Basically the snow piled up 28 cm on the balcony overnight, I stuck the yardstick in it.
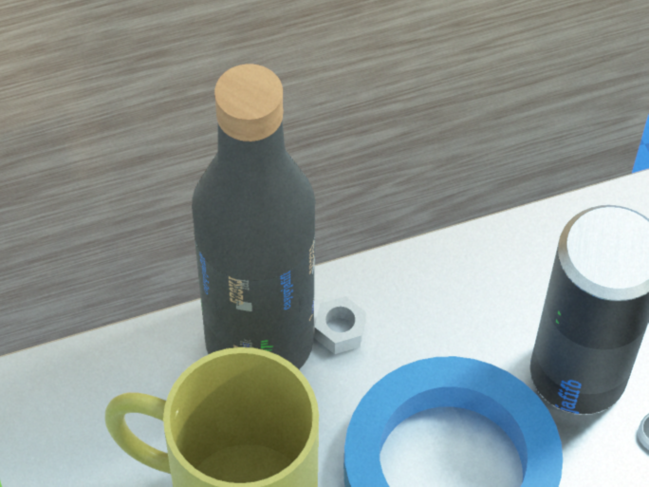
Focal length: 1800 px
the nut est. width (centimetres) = 2.6
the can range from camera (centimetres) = 86.4
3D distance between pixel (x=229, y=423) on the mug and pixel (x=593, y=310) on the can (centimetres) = 19.7
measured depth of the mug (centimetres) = 92.8
